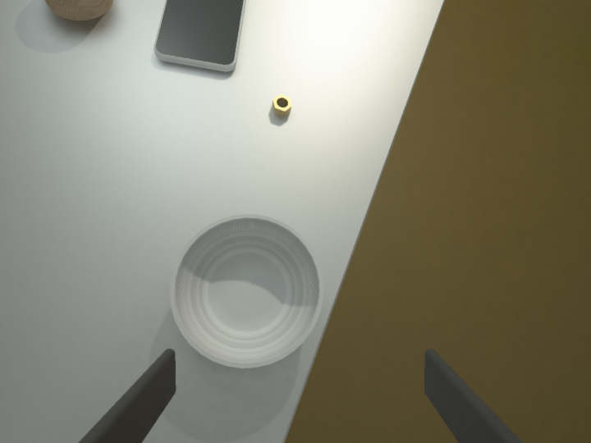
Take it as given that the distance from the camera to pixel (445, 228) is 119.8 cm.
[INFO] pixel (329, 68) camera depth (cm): 32.3
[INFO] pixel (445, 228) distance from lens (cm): 119.8
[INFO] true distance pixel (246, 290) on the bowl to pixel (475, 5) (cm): 187.5
